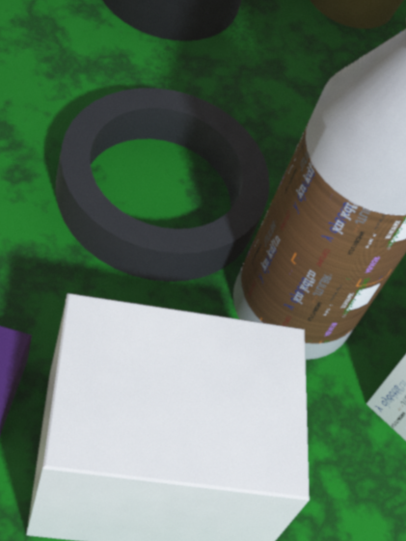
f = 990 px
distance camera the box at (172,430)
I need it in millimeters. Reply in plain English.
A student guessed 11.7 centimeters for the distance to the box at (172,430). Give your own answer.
Depth: 355 mm.
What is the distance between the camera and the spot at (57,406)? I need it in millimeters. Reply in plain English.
Close to 350 mm.
